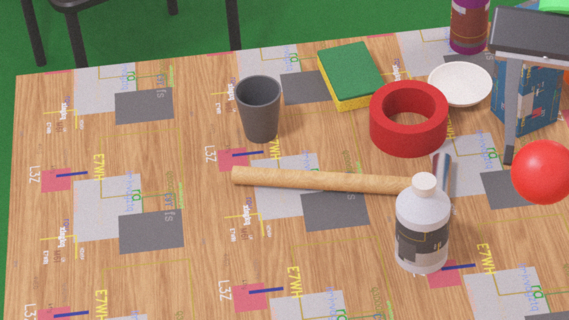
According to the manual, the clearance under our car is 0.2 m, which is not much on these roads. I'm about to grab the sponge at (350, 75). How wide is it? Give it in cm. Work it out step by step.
Distance ≈ 185.3 cm
Endpoints: (326, 85), (375, 64)
Span in pixels = √((375 − 326)² + (85 − 64)²) = 53 px
Focal length ≈ 1270 px
Real span = distance × span in pixels / focal length = 185.3 × 53 / 1270 = 7.7 cm
